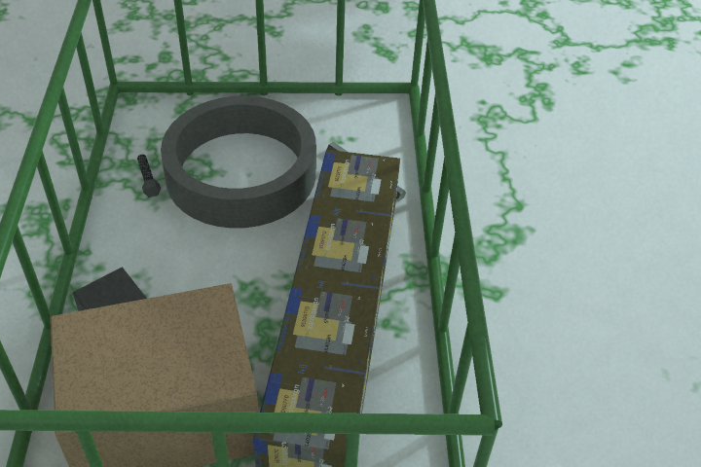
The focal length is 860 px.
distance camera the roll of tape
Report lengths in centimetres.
In camera coordinates, the roll of tape has a depth of 49.1 centimeters.
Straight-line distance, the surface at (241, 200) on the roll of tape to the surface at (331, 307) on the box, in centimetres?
In the real scene, the surface at (241, 200) on the roll of tape and the surface at (331, 307) on the box are separated by 10.1 centimeters, point to point.
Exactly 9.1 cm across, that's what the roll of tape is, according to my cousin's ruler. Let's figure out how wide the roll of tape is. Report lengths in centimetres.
The roll of tape measures 9.1 centimeters across.
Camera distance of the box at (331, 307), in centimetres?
The distance from the camera to the box at (331, 307) is 42.1 centimeters.
